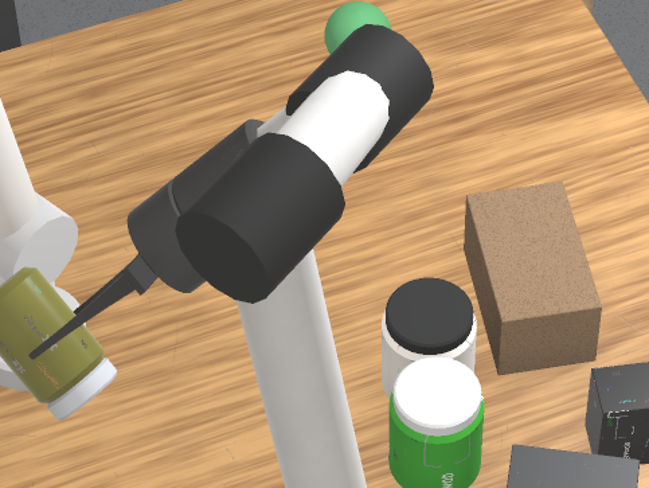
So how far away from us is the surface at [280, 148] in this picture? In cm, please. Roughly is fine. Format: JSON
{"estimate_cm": 145}
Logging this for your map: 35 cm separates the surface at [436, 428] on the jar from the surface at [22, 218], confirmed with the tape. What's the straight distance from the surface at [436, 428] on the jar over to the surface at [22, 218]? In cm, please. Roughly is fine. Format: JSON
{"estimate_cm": 35}
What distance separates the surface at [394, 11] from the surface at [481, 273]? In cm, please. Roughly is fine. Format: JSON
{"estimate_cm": 36}
